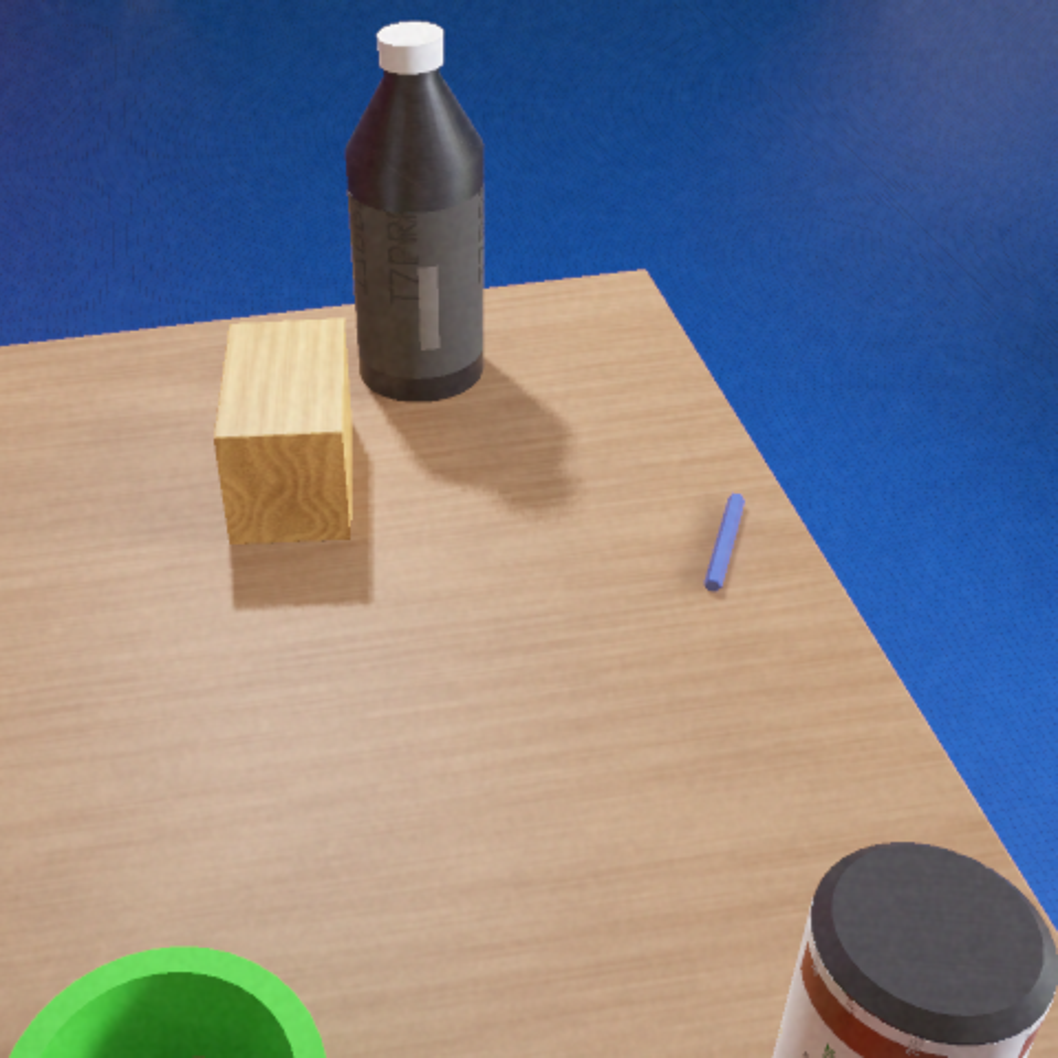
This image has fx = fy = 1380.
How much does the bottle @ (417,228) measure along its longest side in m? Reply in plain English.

It's 0.187 meters long.

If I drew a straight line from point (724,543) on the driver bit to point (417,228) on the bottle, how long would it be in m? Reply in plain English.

I'd say 0.207 meters.

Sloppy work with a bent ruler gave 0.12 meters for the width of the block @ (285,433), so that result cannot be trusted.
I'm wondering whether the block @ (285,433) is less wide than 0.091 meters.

yes

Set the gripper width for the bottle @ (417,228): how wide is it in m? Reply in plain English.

About 0.066 meters across.

